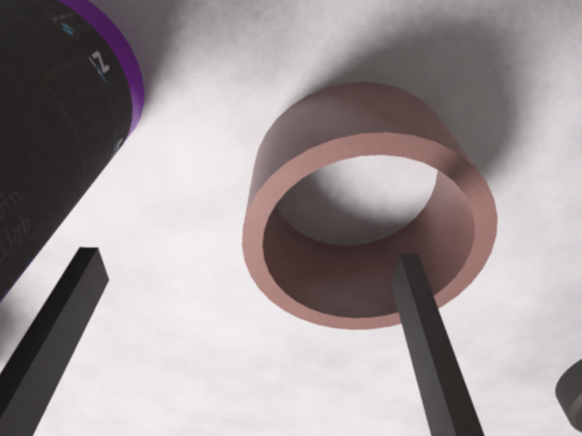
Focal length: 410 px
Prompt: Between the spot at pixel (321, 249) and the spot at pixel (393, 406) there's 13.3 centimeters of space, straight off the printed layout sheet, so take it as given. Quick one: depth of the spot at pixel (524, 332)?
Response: ~20.2 centimeters

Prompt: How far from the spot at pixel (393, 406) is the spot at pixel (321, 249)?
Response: 13.3 centimeters

